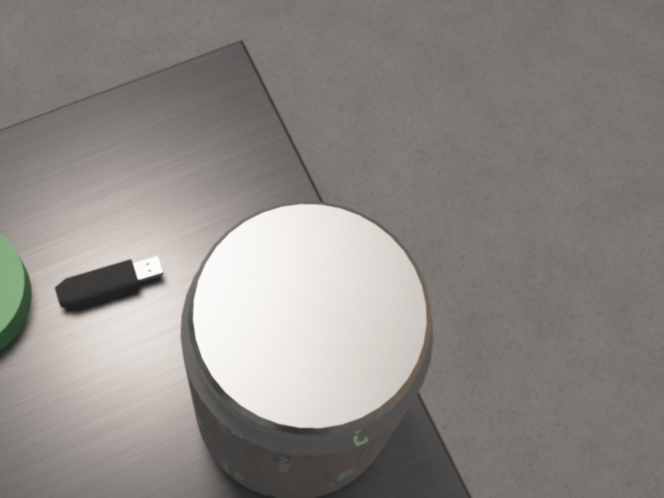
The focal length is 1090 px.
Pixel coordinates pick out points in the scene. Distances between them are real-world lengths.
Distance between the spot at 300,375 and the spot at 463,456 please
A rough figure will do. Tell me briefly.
Just about 95cm.

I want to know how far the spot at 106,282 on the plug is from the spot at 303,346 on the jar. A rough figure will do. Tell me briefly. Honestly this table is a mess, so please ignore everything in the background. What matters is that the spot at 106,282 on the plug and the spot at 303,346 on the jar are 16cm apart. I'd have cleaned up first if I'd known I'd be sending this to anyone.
Straight line: 16cm.

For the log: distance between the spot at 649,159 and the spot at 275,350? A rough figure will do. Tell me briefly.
112cm

